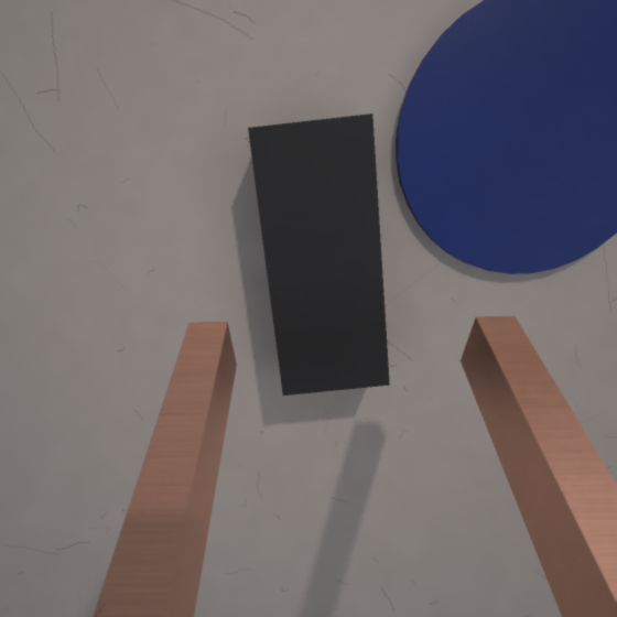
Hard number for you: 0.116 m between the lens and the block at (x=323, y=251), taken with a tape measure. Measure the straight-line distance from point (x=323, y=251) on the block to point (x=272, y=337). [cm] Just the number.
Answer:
4.3
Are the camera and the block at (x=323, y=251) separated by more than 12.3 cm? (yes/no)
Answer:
no
